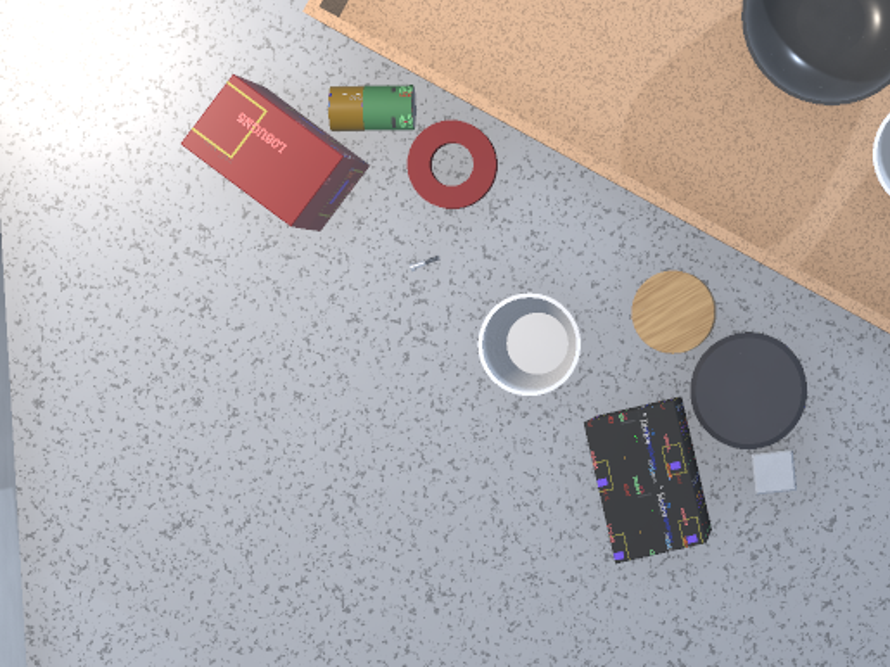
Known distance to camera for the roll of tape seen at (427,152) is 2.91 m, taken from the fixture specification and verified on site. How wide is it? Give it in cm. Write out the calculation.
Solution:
Depth = 291.0 cm (from the question)
Opposite edges: (408, 164), (496, 164)
Span in the image = 496 - 408 = 88 px
Focal length ≈ 3980 px
Actual span = depth * span in the image / focal length = 291.0 * 88 / 3980 = 6.4 cm
